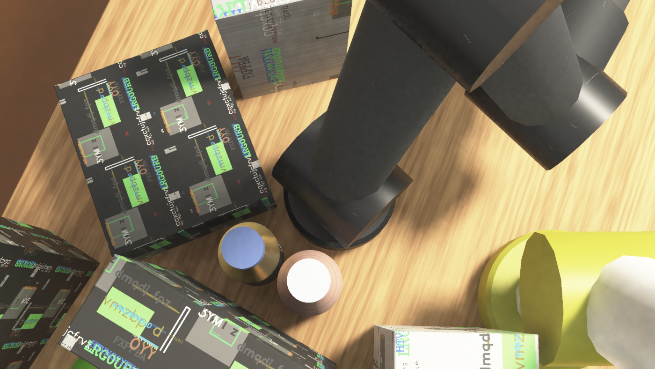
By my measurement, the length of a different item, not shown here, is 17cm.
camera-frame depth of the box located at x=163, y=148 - 55.1cm
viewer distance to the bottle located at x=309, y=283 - 45.2cm
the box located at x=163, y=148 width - 13.8cm
